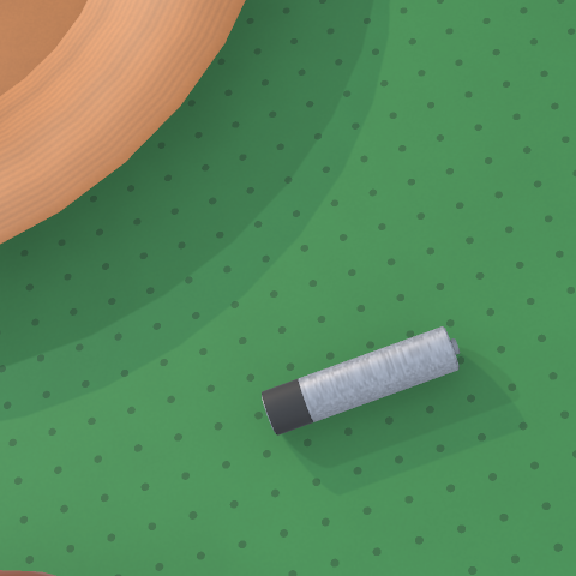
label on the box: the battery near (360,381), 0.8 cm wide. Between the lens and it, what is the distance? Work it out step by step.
Physical size ≈ 0.8 cm (as stated)
Opposite edges: (354, 358), (369, 401)
Apparent size = sqrt((369 - 354)^2 + (401 - 358)^2) = 46 px
Focal length ≈ 1660 px
Depth = focal length * physical size / apparent size = 1660 * 0.8 / 46 = 28.9 cm
